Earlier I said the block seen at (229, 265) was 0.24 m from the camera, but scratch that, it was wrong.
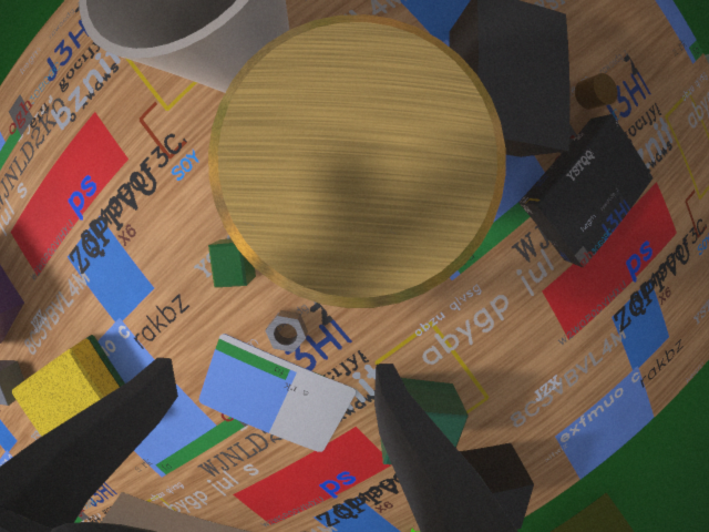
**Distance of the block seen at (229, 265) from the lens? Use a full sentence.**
In camera coordinates, the block seen at (229, 265) has a depth of 0.179 m.

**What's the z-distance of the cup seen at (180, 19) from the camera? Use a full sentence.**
The depth of the cup seen at (180, 19) is 0.133 m.

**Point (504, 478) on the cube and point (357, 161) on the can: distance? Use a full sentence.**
The direct distance between point (504, 478) on the cube and point (357, 161) on the can works out to 0.21 m.

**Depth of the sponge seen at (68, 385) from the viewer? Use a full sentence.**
In camera coordinates, the sponge seen at (68, 385) has a depth of 0.187 m.

